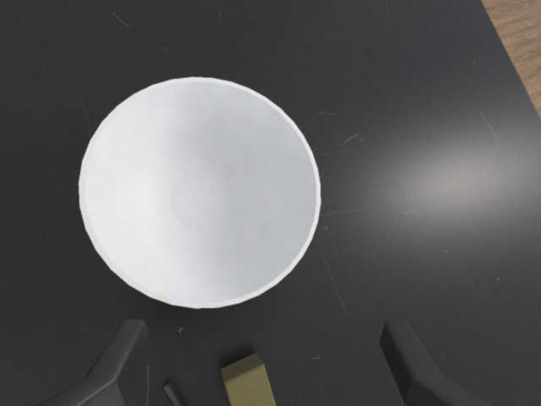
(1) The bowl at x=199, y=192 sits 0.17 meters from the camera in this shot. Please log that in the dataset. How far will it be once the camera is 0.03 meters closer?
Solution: 0.14 meters
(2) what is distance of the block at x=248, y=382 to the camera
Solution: Approximately 0.145 meters
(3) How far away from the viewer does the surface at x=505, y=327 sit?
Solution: Approximately 0.227 meters
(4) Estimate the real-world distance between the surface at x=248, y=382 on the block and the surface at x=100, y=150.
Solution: Approximately 0.14 meters
